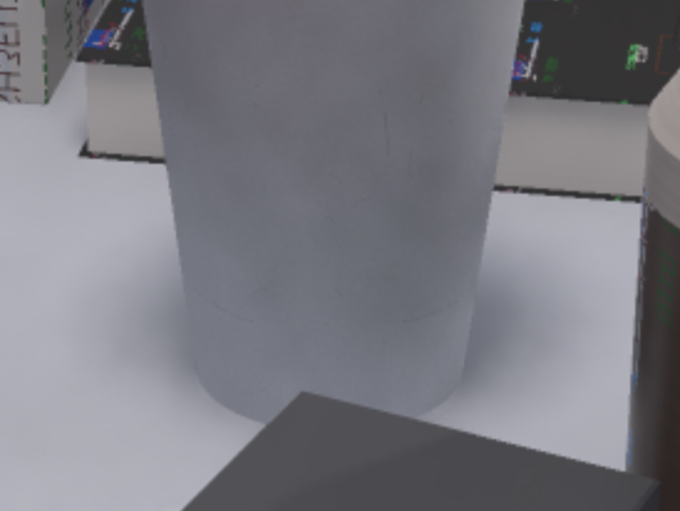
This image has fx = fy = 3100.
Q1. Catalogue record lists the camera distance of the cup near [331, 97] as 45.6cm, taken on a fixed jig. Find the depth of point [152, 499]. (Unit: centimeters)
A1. 47.2

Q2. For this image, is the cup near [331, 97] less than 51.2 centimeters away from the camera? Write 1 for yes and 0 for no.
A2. 1

